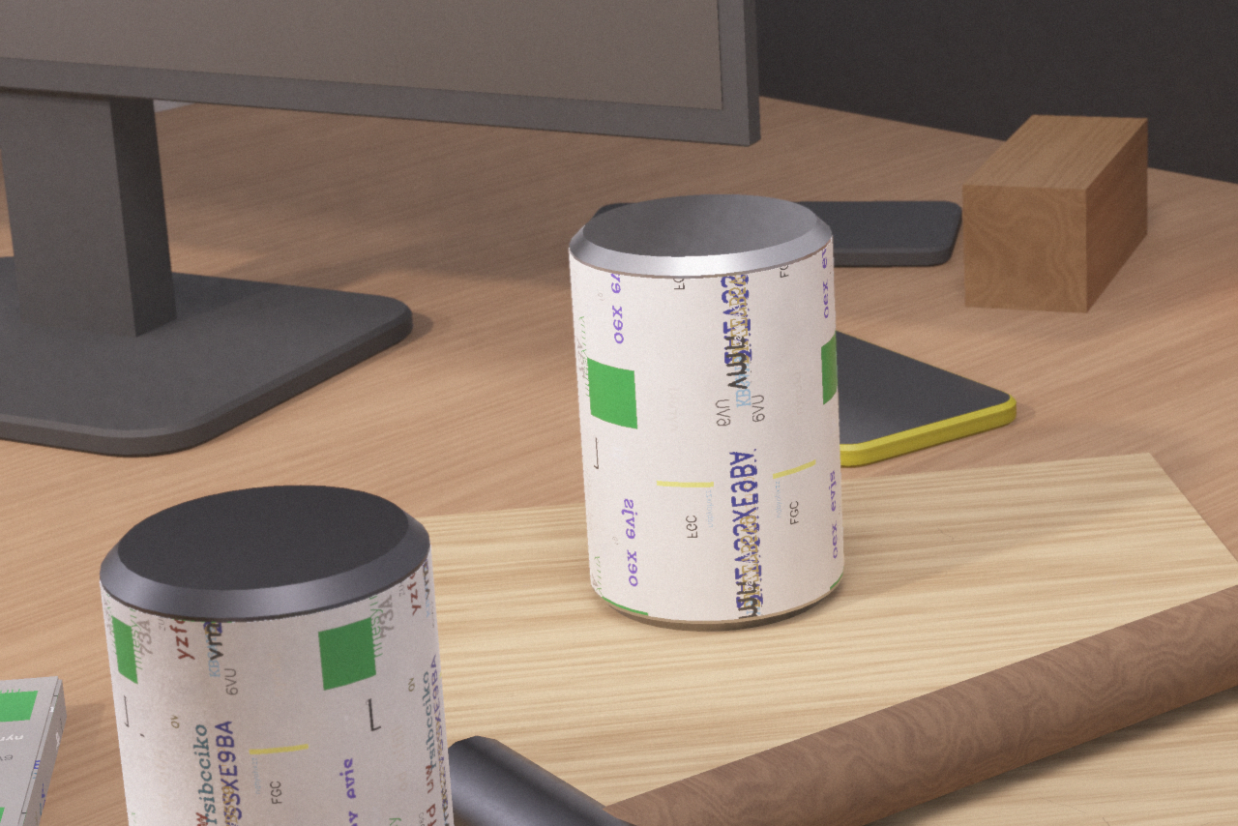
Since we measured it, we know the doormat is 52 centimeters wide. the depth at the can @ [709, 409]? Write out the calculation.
Real size ≈ 7.3 cm
Edge pixels: (581, 421), (838, 404)
Size in pixels = √((838 - 581)² + (421 - 404)²) = 258 px
Focal length ≈ 3050 px
Distance = focal length × real size / size in pixels = 3050 × 7.3 / 258 = 86.3 cm
